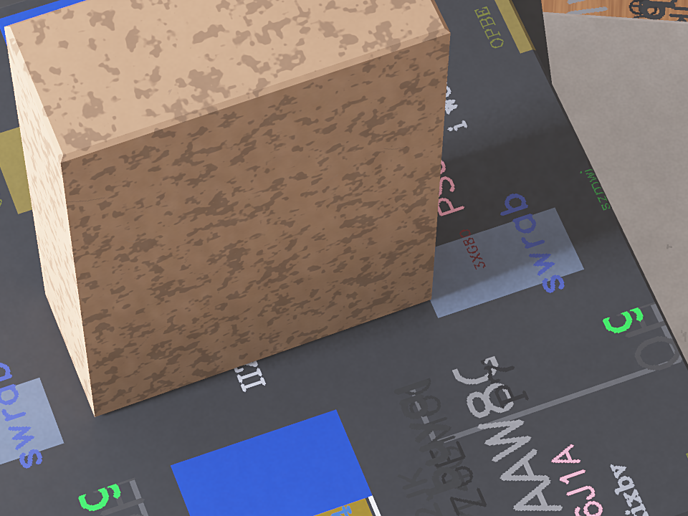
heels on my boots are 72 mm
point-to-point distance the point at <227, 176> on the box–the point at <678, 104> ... 195 mm.
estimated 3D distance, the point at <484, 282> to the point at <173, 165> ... 102 mm.
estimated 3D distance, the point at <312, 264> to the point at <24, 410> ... 64 mm.
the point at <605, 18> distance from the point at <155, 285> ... 192 mm.
